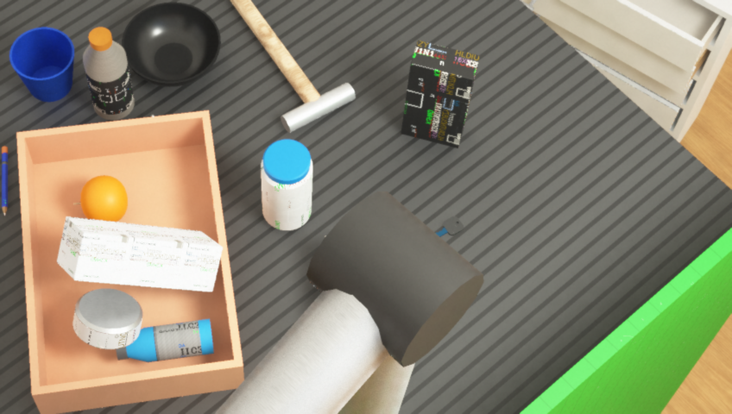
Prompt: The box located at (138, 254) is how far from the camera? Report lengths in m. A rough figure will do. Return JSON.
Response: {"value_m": 1.7}

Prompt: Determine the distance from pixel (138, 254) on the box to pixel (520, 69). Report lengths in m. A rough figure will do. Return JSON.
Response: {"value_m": 0.7}

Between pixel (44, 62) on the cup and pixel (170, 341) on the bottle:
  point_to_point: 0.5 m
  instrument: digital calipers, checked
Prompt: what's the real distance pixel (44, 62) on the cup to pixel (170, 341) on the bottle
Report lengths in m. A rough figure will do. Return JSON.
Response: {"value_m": 0.5}

